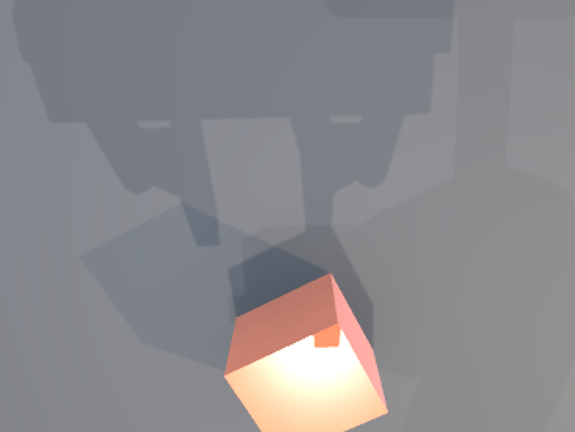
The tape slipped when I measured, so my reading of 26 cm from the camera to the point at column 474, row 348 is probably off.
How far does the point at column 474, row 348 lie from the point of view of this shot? 19.6 cm.
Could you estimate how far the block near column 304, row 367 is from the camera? Roughly 15.8 cm.
